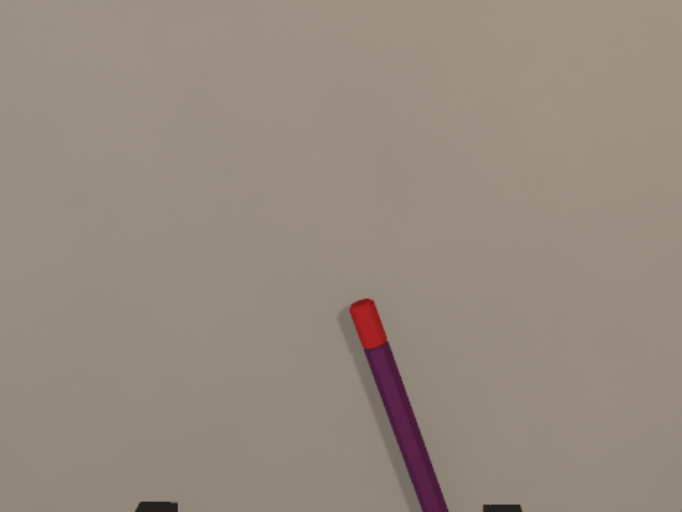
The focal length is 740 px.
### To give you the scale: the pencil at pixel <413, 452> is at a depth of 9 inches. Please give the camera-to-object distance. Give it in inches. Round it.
The camera is 9 inches from the pencil at pixel <413, 452>.

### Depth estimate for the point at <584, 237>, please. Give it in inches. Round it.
That's 9 inches.

